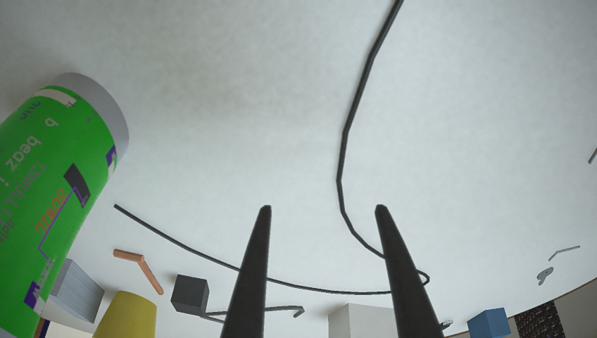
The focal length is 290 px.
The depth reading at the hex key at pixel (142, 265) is 230 mm.
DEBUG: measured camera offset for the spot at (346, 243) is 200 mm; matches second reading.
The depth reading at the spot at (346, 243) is 200 mm.
